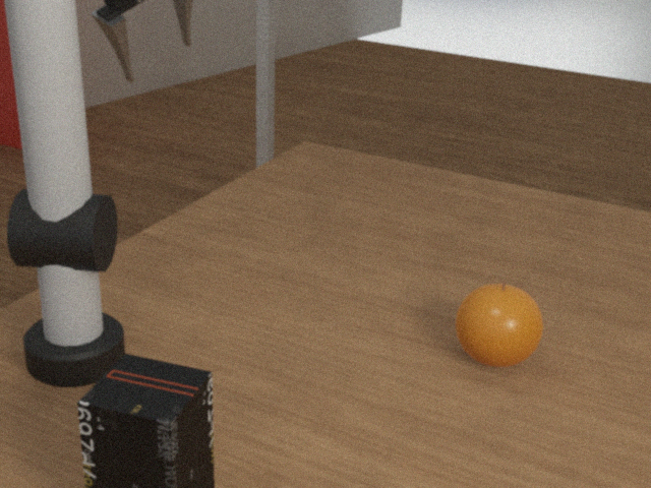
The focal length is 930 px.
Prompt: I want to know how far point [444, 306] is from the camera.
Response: 101.6cm

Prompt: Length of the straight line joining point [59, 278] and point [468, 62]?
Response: 445.3cm

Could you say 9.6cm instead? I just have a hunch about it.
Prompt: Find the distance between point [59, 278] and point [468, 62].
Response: 445.3cm

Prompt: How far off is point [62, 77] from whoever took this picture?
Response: 74.7cm

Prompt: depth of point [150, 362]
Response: 67.7cm

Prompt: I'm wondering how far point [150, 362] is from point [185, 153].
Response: 296.1cm

